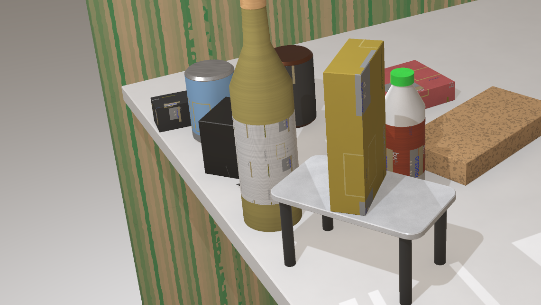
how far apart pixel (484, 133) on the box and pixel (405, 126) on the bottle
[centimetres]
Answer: 15.5
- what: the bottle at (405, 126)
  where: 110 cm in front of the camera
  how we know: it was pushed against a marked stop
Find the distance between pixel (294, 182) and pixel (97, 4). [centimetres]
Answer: 70.1
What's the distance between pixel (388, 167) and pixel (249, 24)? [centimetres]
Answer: 28.3
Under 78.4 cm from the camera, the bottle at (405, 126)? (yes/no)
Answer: no
